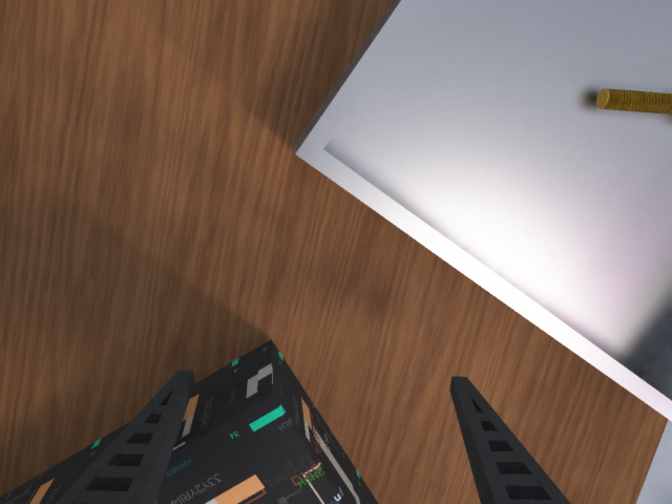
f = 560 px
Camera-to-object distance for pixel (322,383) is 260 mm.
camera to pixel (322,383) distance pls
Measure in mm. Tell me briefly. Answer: Depth: 260 mm.
